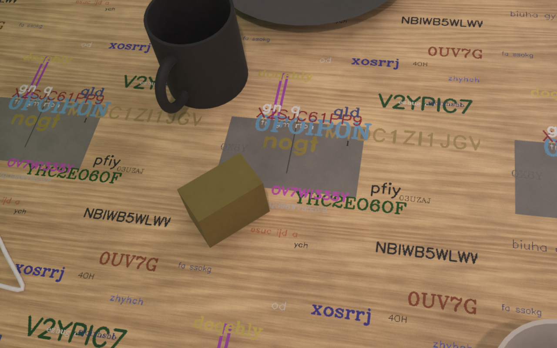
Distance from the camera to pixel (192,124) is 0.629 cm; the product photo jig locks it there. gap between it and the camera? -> About 0.629 metres, going by the photo. Is 0.629 cm a typo?
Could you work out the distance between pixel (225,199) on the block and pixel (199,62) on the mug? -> 0.14 metres or so.
